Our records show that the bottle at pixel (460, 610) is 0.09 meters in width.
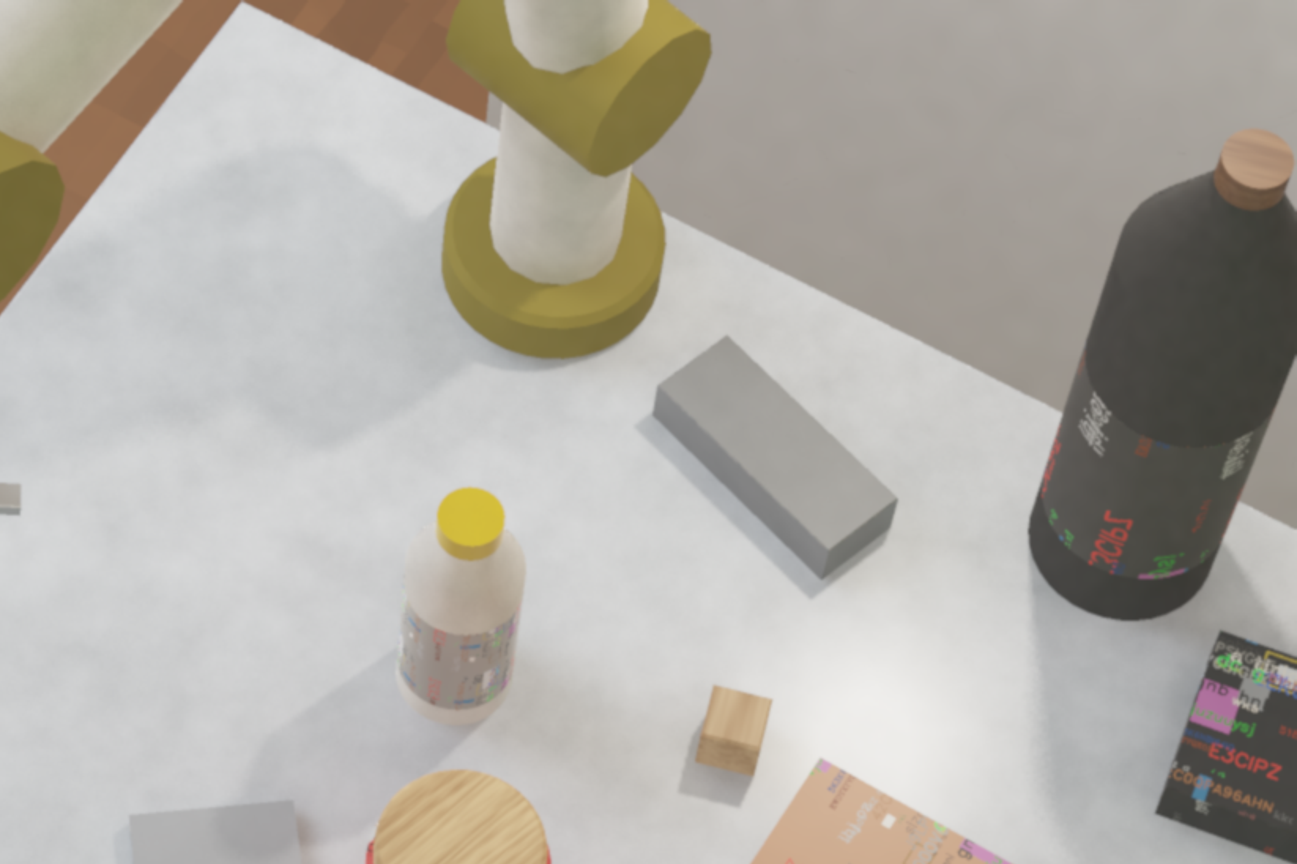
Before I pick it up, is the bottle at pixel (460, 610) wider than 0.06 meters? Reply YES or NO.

YES

